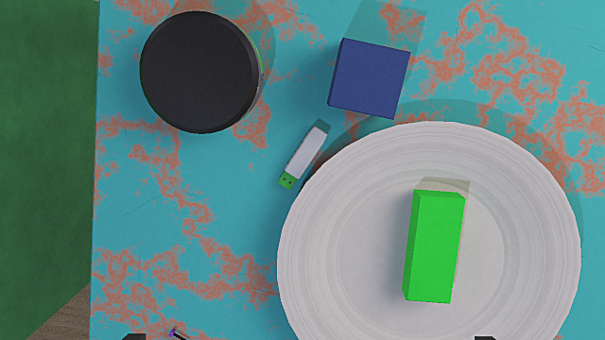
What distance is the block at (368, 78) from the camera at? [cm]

30.1 cm.

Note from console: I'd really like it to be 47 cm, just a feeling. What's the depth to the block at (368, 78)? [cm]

30.1 cm.

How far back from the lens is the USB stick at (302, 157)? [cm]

34.9 cm.

